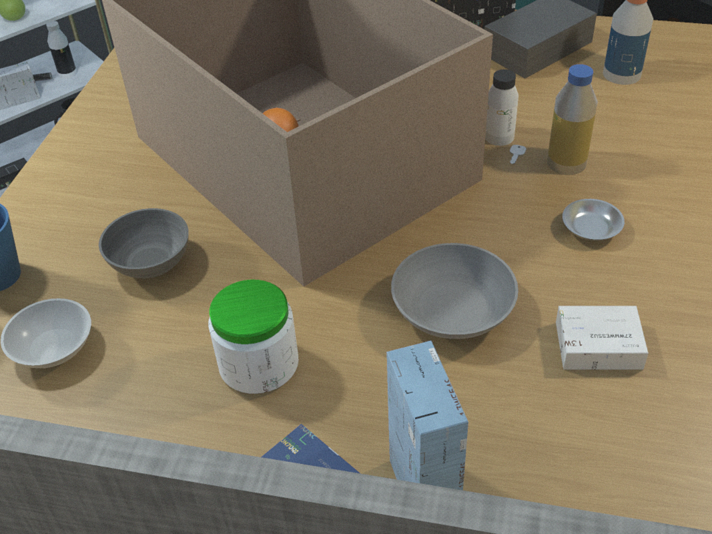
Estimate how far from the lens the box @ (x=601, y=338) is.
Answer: About 95.8 cm.
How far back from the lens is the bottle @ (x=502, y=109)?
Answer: About 120.7 cm.
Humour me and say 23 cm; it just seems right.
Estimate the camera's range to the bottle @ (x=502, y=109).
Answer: About 120.7 cm.
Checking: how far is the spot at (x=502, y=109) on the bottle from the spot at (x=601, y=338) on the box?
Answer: About 38.8 cm.
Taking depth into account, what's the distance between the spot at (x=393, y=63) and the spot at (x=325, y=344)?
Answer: About 43.2 cm.
